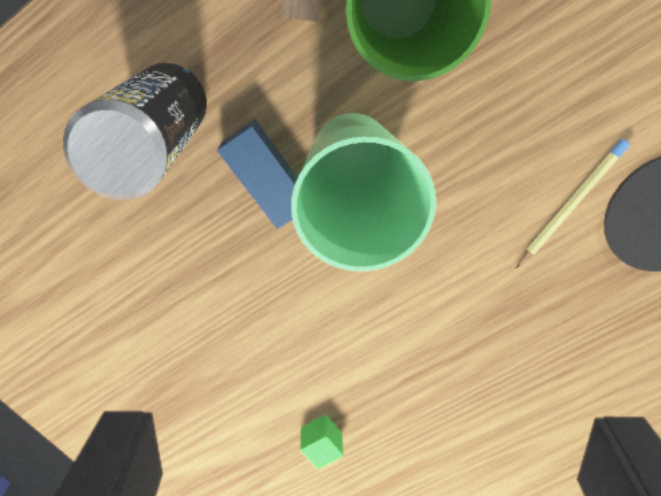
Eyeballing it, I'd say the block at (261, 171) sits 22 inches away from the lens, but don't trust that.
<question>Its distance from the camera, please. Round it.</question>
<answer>16 inches</answer>
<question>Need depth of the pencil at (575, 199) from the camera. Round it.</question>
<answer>18 inches</answer>
